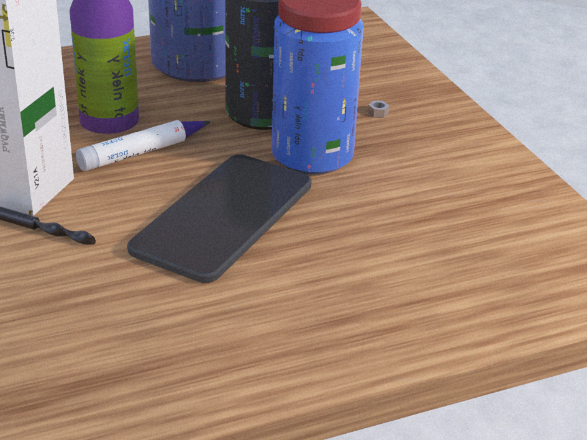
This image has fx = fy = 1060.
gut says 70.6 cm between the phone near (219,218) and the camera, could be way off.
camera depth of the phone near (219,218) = 78.1 cm
